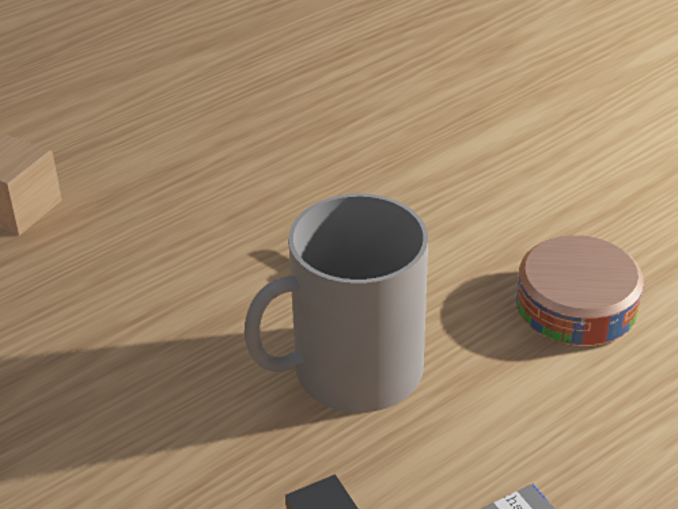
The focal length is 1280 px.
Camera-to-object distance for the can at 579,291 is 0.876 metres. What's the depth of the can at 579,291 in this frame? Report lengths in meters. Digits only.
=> 0.876
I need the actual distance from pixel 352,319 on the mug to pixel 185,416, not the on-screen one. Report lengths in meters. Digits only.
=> 0.139
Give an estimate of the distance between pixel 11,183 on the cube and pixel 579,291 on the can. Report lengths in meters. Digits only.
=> 0.423
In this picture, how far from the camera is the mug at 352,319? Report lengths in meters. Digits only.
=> 0.787
